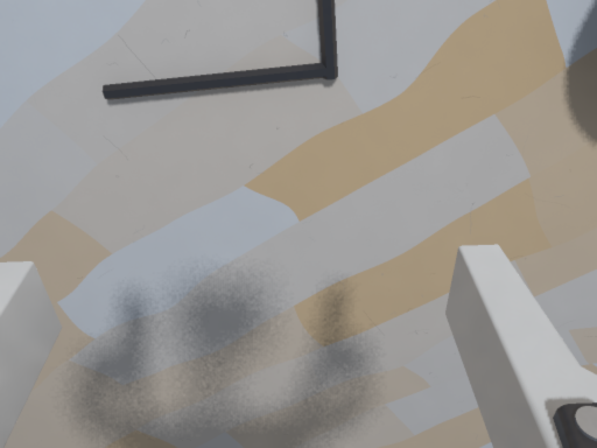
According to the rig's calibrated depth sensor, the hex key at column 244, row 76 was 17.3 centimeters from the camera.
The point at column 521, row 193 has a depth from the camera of 21.1 centimeters.
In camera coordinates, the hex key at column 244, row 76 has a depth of 17.3 centimeters.
